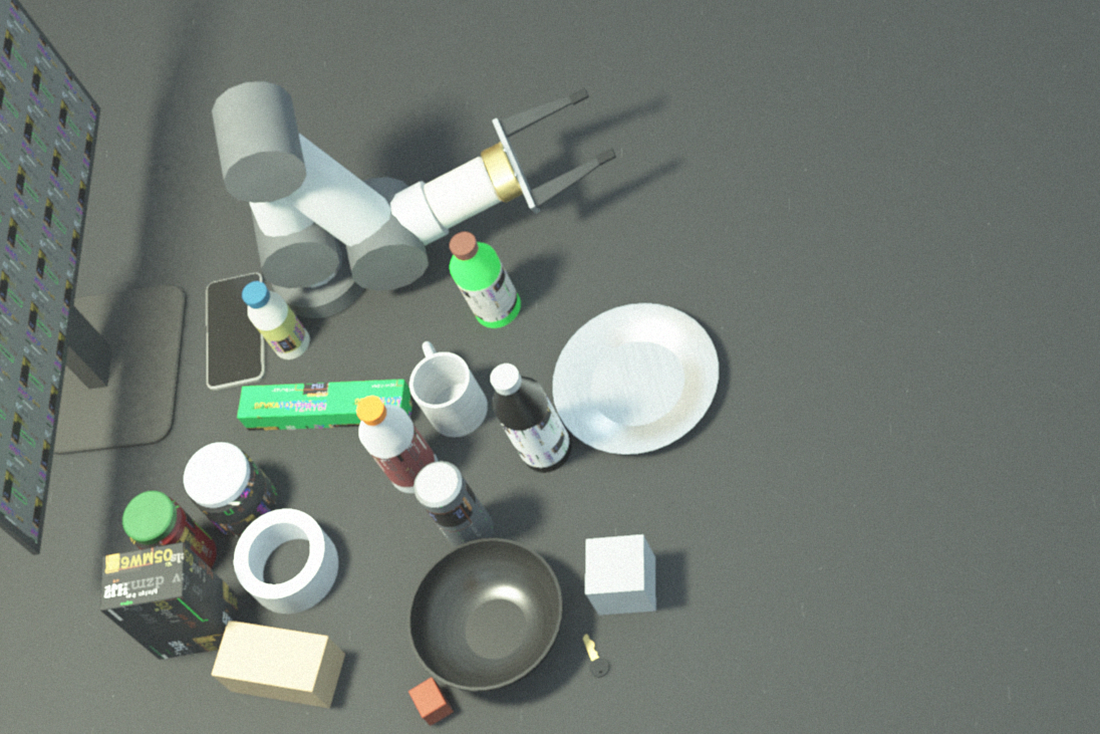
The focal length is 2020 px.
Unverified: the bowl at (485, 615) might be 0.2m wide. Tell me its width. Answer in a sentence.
I'd put it at 0.17m.

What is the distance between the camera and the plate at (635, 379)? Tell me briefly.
Close to 2.28m.

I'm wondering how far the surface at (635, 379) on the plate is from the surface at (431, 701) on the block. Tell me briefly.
Looks like 0.43m.

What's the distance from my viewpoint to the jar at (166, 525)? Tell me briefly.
Somewhere near 2.22m.

